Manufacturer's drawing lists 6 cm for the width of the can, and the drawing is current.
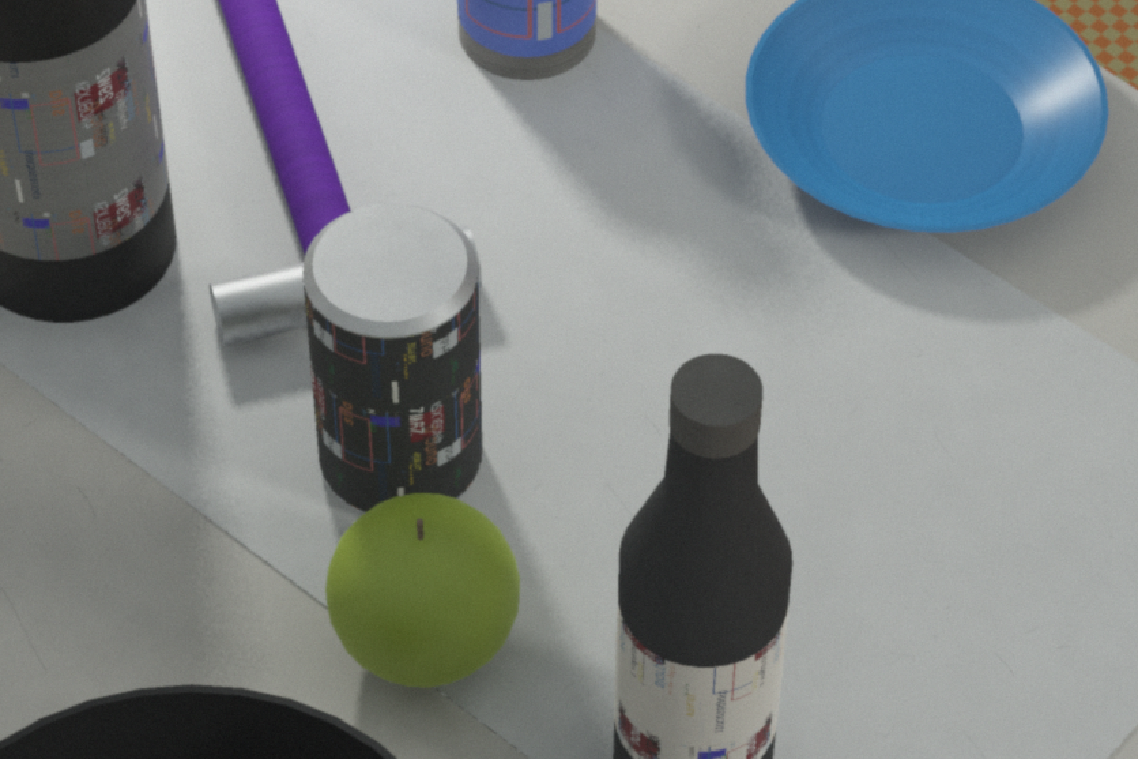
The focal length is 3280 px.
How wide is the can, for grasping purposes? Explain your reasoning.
Real size: about 6.0 cm (your figure)
Answer: 6.0 cm
